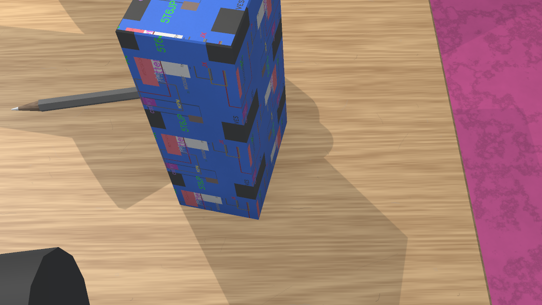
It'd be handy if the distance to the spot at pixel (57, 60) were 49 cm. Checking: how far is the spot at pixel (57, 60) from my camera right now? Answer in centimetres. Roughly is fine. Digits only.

51

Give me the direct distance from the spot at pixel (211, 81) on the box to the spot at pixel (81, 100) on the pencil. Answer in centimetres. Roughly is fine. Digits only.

21

